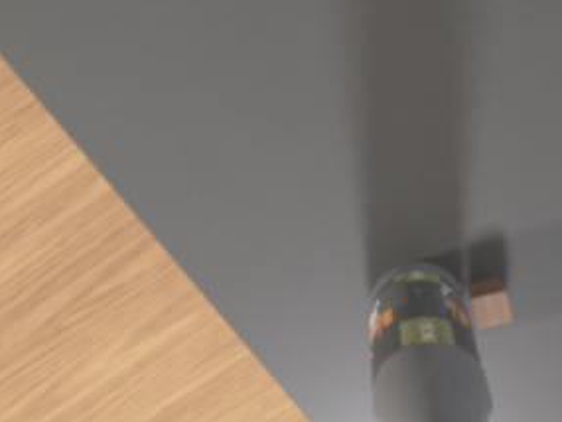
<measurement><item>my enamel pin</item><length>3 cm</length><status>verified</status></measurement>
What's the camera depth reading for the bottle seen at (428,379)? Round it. It's about 39 cm away.
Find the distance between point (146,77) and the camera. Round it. 49 cm from the camera.
